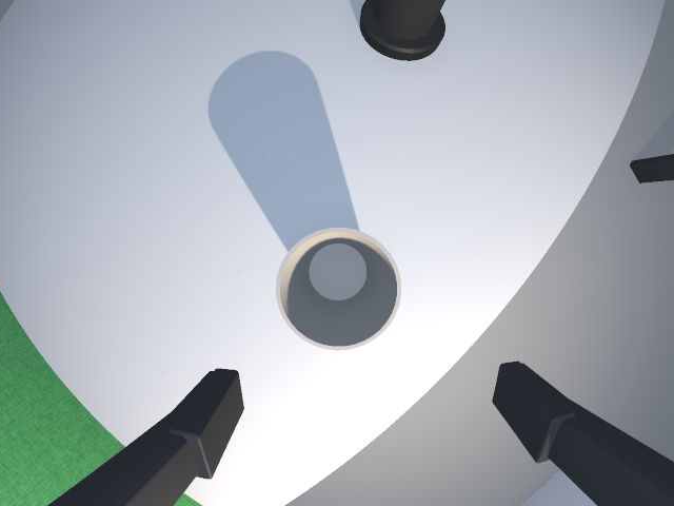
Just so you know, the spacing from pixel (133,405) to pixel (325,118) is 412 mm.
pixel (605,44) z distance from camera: 269 mm
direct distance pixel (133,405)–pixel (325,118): 412 mm
